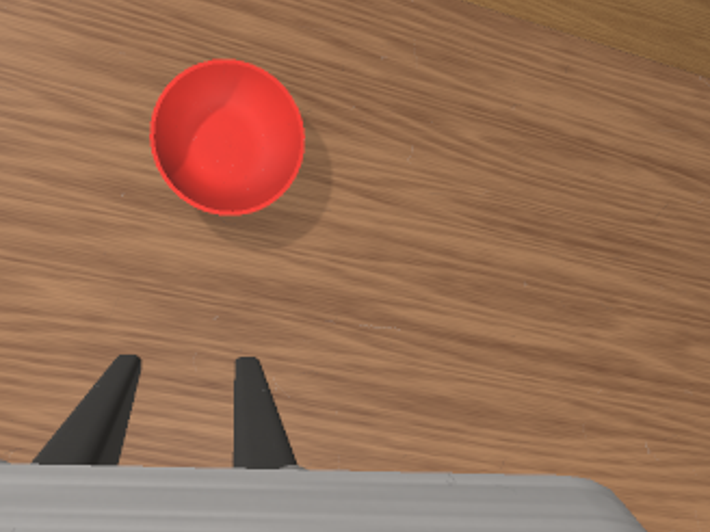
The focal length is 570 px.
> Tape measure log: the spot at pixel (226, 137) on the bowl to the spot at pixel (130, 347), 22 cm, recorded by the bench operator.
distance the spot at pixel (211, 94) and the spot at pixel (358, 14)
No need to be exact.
Around 18 cm.
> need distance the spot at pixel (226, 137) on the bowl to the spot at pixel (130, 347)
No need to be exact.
22 cm.
